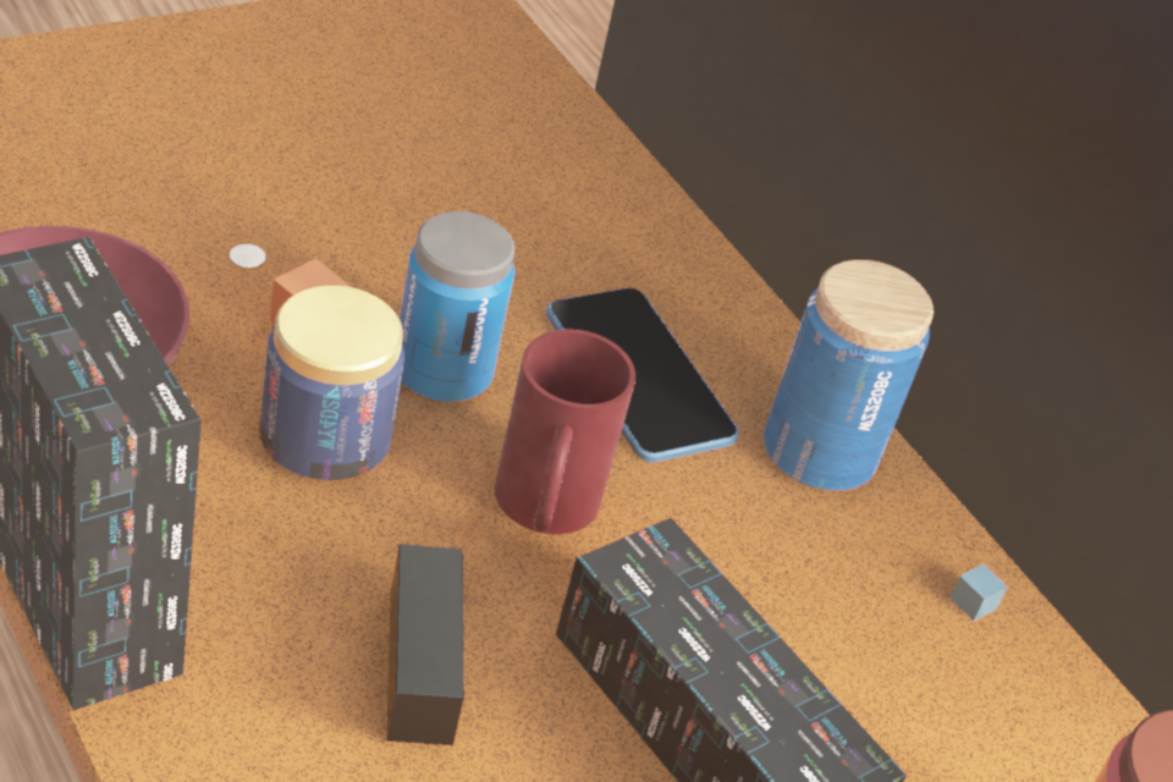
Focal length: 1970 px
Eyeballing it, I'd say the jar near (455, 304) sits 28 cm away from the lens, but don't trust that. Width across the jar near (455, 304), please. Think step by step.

Depth ~ 122.7 cm
Edge pixels: (404, 296), (504, 316)
Span in the image = sqrt((504 - 404)**2 + (316 - 296)**2) = 102 px
True span = depth * span in the image / focal length = 122.7 * 102 / 1970 = 6.4 cm
